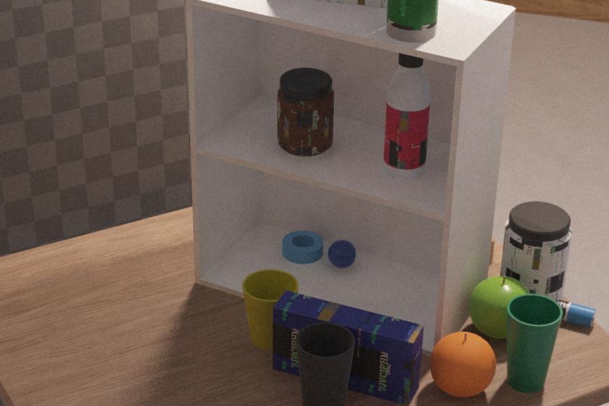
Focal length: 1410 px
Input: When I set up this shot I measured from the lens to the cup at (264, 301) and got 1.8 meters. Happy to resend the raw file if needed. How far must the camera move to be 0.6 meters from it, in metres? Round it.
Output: 1.2 meters
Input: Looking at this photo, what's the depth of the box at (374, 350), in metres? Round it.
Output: Approx. 1.7 meters
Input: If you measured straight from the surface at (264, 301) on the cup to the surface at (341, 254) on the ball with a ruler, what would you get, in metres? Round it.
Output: Approx. 0.2 meters
